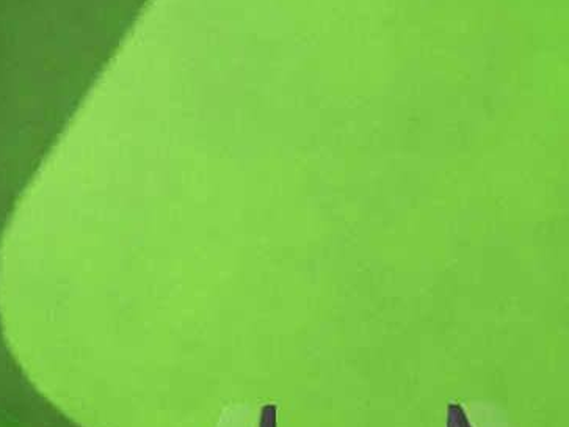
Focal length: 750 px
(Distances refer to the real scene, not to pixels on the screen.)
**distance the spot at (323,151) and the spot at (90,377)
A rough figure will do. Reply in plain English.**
Close to 10 cm.

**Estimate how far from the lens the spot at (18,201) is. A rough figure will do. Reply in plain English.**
The depth is 21 cm.

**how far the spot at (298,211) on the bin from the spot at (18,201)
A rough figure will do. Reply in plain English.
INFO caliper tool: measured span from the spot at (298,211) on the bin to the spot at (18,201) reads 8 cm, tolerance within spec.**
I get 8 cm.

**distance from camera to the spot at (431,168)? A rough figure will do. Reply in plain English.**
The depth is 21 cm.

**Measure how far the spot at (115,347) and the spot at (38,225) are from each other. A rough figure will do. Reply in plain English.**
4 cm

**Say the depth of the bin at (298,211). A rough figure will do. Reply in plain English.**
That's 21 cm.

